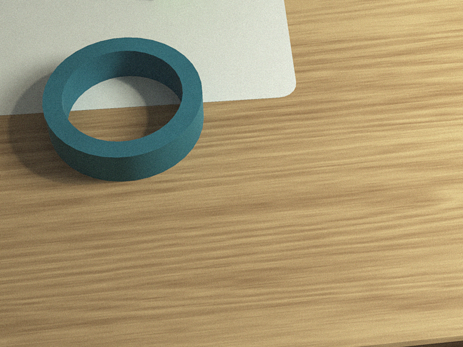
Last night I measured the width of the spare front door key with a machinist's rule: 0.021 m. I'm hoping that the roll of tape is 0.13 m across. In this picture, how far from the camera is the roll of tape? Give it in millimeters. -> Approximately 567 mm
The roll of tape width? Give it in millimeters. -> Approximately 98 mm
